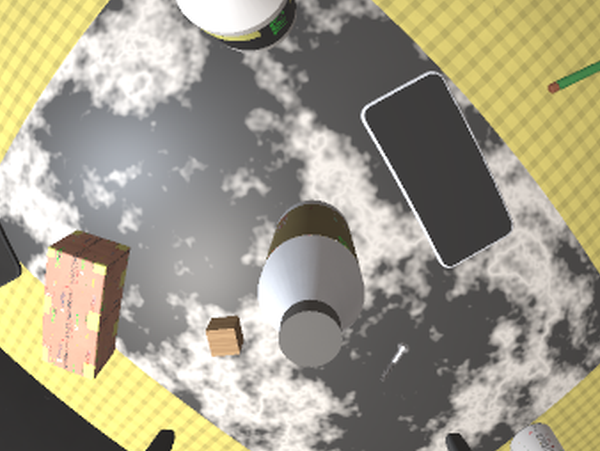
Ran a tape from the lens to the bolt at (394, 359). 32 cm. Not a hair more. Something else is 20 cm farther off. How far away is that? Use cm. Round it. 52 cm
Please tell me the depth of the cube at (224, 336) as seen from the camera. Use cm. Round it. 30 cm
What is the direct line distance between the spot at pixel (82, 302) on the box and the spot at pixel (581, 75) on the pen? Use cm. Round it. 37 cm
